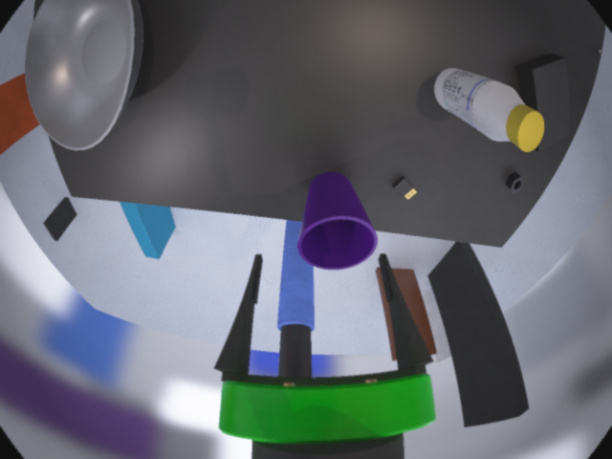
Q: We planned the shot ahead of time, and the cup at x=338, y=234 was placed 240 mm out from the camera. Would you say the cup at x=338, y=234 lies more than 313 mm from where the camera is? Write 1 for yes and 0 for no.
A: 0
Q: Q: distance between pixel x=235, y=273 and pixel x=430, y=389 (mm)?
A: 2085 mm.
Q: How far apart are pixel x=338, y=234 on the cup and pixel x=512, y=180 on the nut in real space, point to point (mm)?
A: 263 mm.
